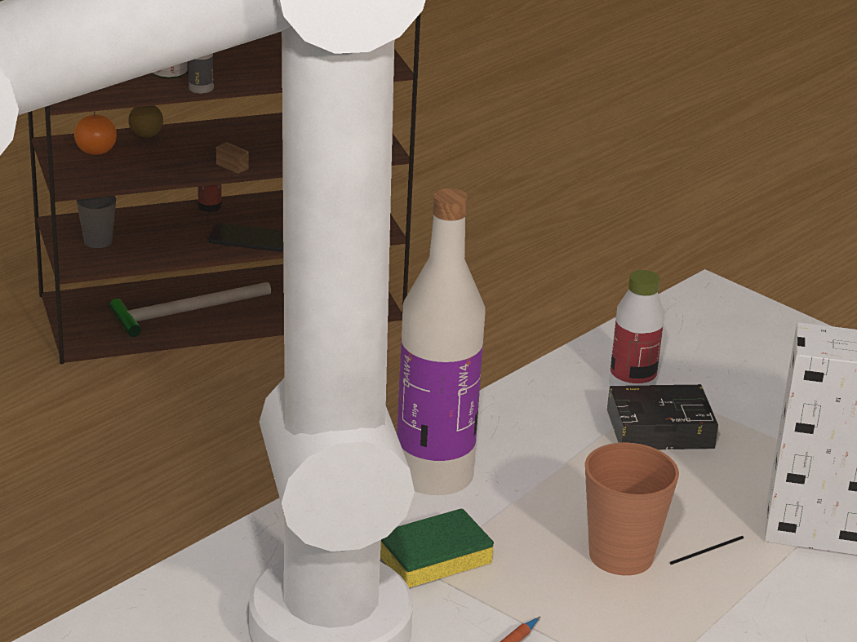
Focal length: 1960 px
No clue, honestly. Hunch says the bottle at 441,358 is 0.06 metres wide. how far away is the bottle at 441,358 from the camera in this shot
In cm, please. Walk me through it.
Real size ≈ 7.5 cm
Endpoints: (401, 339), (483, 344)
Size in the image = sqrt((483 - 401)^2 + (344 - 339)^2) = 82 px
Distance = focal length * real size / size in the image = 1960 * 7.5 / 82 = 179.3 cm
